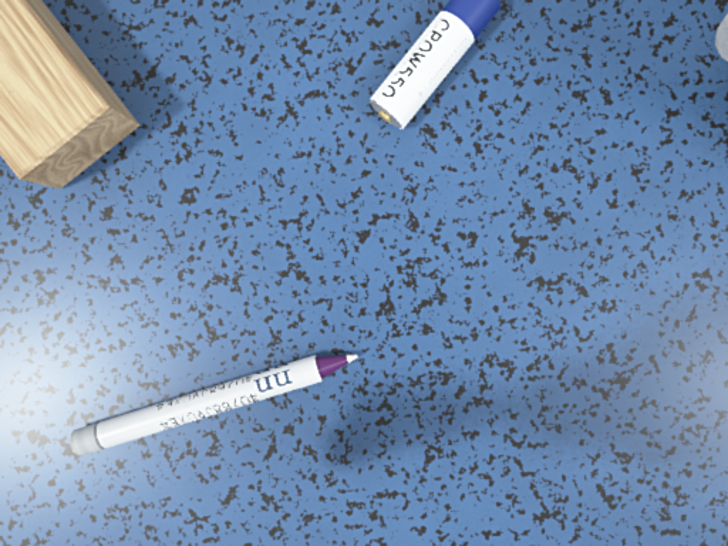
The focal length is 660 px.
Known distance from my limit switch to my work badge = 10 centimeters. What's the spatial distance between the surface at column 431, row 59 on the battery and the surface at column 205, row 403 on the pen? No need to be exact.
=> Around 13 centimeters
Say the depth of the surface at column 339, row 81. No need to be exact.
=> Around 22 centimeters
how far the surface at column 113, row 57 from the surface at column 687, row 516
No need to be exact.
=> Around 25 centimeters
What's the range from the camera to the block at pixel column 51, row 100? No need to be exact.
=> Around 19 centimeters
